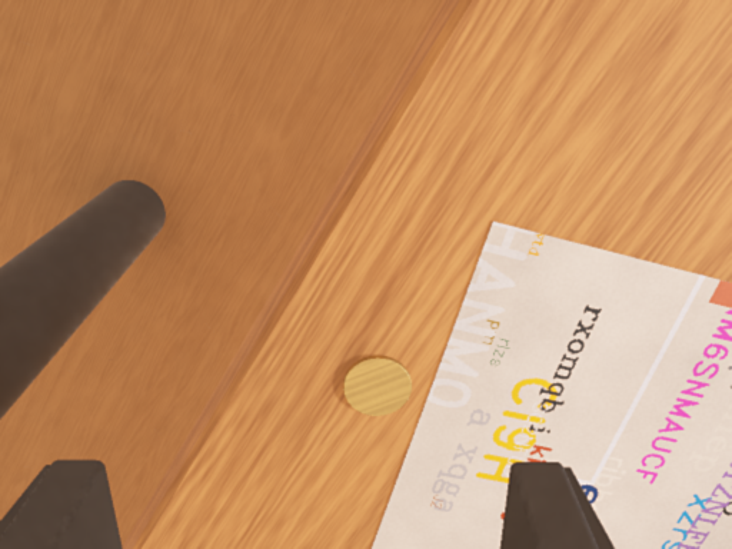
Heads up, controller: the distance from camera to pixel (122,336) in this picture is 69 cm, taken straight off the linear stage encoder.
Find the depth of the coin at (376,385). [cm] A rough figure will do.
12 cm.
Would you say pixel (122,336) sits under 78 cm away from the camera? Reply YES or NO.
YES.
